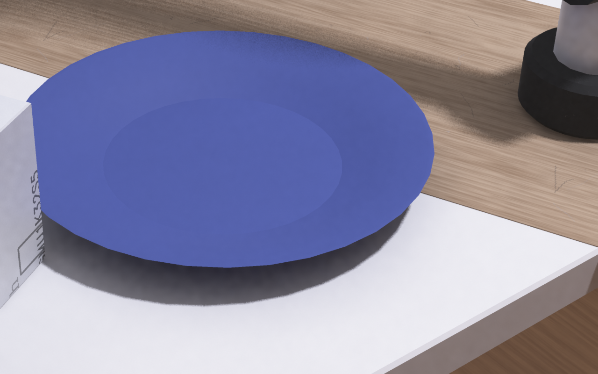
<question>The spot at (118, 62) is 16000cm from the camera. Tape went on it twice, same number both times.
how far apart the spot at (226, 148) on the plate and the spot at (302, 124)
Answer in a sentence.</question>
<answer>I'd say 5cm.</answer>
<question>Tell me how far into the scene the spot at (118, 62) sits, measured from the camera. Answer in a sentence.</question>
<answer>About 78.4cm, going by the photo. Is 16000cm a typo?</answer>
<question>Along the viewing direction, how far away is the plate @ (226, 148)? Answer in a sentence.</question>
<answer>It's roughly 74cm from the lens.</answer>
